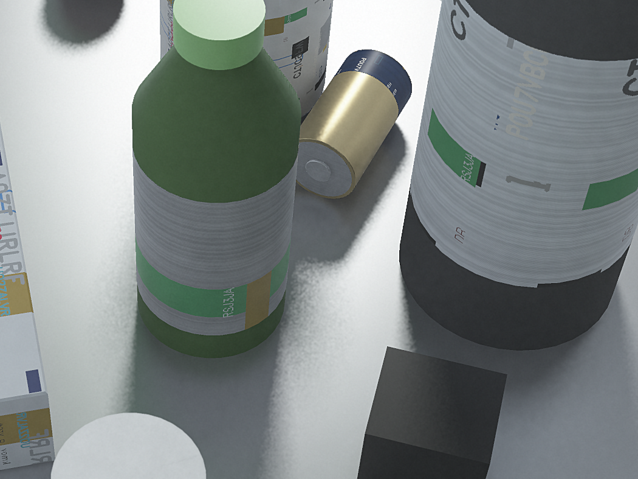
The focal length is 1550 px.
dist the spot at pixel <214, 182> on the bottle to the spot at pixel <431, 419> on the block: 0.11 m.
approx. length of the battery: 0.068 m.
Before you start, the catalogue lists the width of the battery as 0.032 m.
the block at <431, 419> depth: 0.53 m.
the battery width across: 0.032 m.
